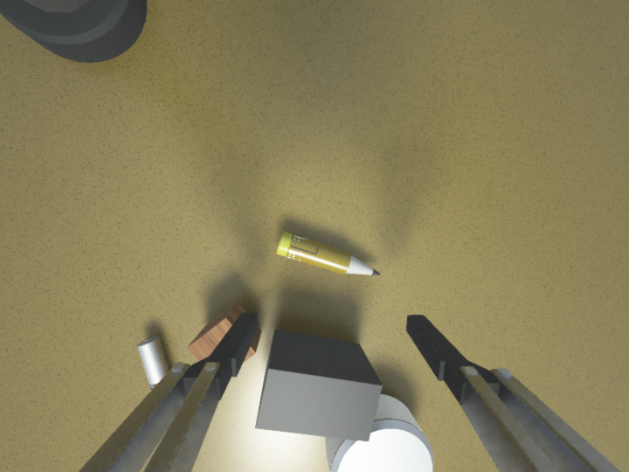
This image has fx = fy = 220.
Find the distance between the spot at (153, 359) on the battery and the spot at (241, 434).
The distance is about 102mm.
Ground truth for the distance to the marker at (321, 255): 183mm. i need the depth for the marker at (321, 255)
The depth is 183mm.
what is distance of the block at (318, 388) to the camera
152mm.
